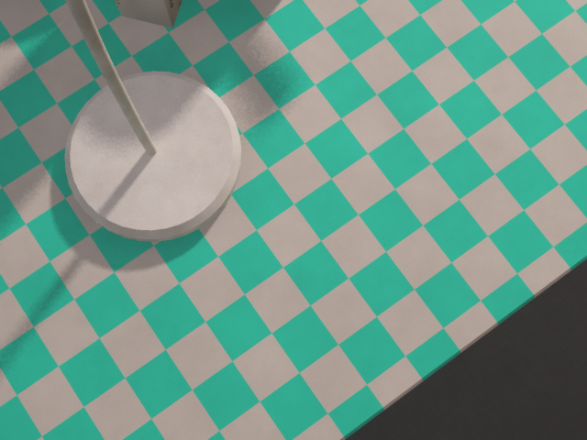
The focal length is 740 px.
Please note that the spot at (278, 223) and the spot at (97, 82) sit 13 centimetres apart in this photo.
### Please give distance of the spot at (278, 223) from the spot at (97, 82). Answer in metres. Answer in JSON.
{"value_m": 0.13}

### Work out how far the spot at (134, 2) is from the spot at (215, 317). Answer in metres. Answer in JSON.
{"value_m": 0.177}

